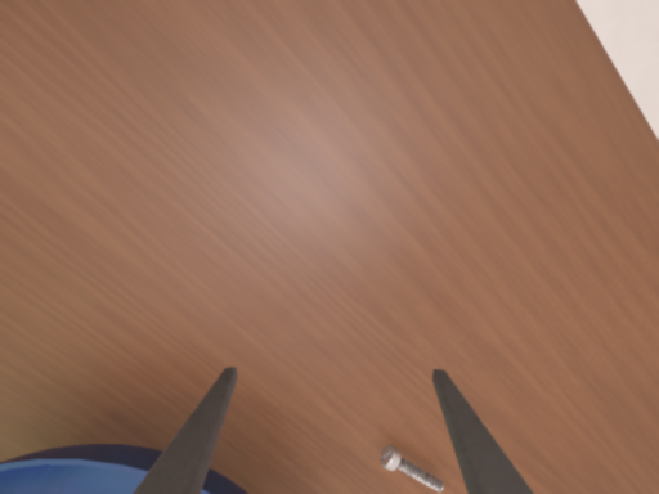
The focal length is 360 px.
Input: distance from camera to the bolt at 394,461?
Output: roughly 160 millimeters
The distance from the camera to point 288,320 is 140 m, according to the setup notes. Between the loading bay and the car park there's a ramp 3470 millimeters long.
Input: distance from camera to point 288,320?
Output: It looks closer to 143 millimeters, so I'd double-check that 140 m.
